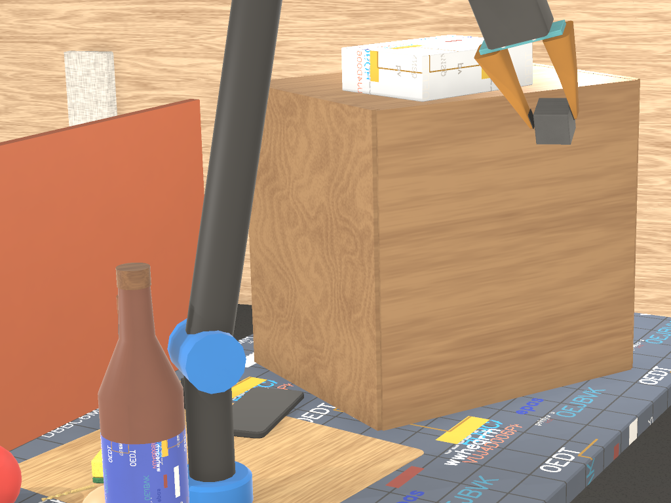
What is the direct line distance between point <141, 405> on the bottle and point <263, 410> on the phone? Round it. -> 0.5 m
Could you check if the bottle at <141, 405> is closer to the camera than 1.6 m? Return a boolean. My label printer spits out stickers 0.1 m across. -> true
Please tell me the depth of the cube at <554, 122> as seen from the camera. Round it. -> 1.5 m
